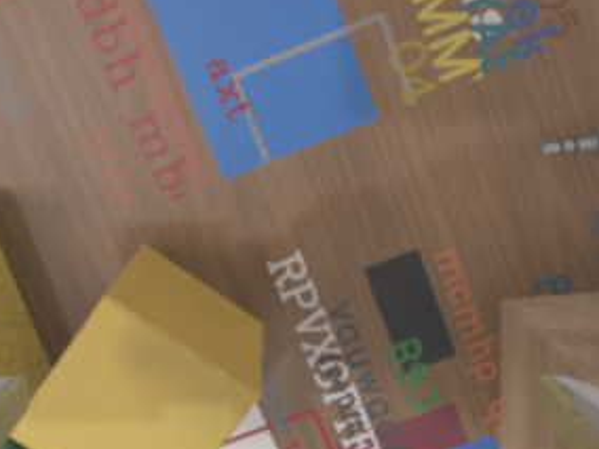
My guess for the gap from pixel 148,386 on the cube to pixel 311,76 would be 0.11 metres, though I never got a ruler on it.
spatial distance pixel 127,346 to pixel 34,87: 0.07 metres.
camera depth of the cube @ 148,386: 0.12 metres.
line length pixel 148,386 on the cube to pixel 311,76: 0.08 metres.
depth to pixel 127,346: 0.12 metres.
